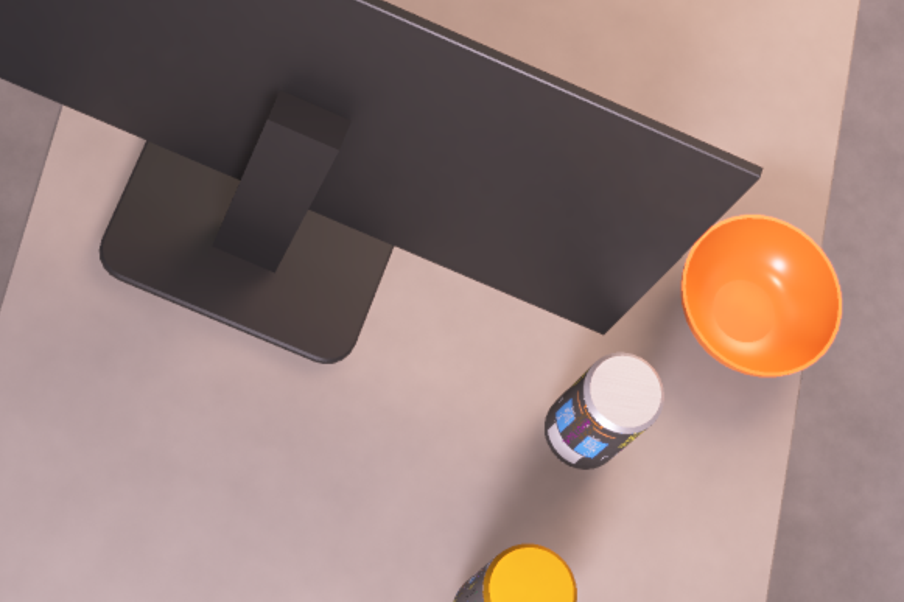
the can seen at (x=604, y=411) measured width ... 0.06 m
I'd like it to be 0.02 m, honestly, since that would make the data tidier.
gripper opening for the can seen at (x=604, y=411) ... 0.06 m
